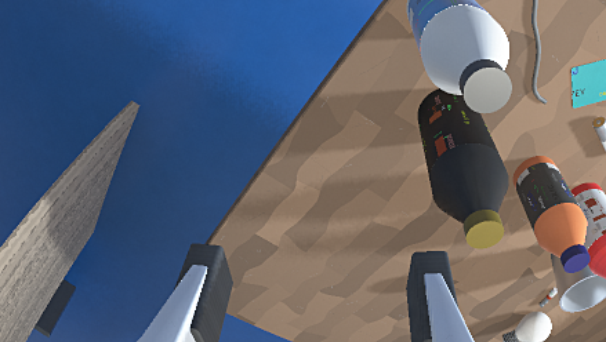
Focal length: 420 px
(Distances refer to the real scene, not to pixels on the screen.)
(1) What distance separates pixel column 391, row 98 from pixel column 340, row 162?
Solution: ~10.3 centimetres
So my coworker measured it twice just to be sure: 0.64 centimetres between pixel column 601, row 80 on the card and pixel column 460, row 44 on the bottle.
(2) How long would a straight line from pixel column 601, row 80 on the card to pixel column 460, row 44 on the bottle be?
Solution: It looks closer to 28.6 centimetres, so I'd double-check that 0.64 centimetres.
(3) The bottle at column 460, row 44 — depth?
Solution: ~24.4 centimetres
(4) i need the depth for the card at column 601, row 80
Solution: ~39.3 centimetres
